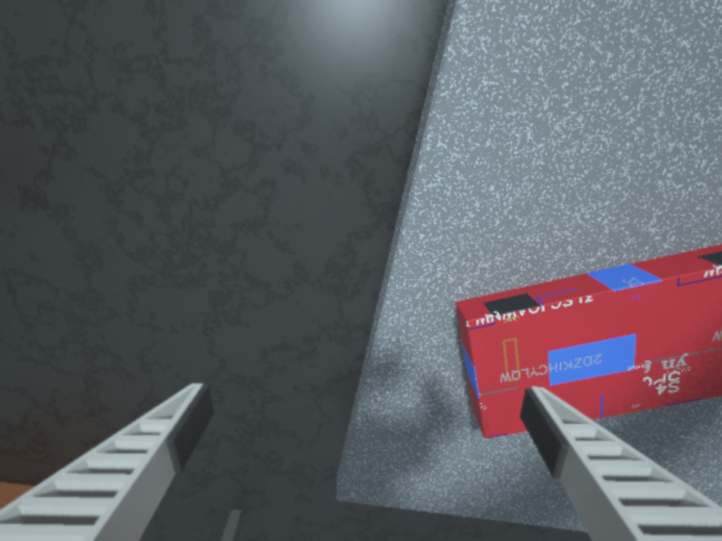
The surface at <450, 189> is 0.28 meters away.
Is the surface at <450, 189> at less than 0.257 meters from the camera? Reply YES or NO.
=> NO.
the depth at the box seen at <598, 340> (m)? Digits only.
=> 0.291
